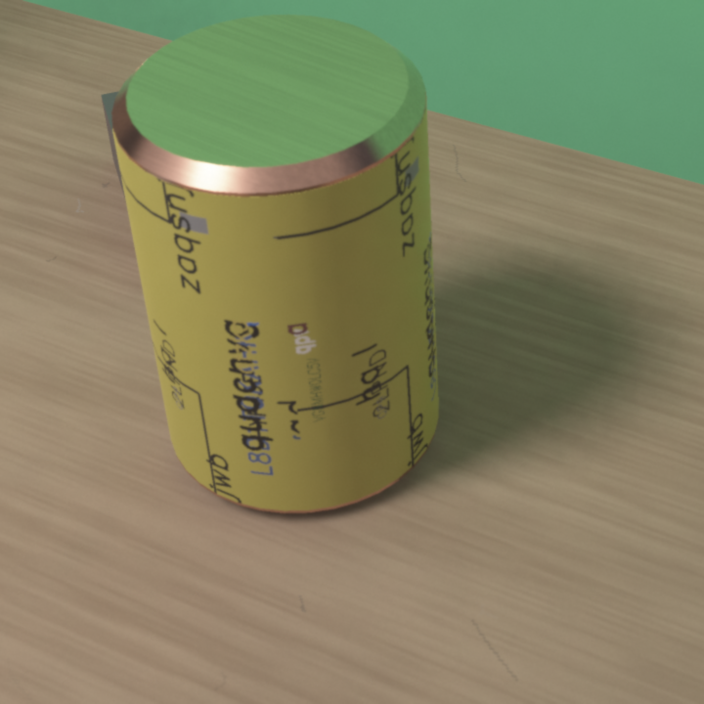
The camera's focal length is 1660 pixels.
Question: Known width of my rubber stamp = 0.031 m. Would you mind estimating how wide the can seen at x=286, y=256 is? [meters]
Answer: 0.071 m.

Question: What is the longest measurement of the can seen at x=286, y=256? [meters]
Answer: 0.126 m.

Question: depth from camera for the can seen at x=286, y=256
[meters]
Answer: 0.375 m.

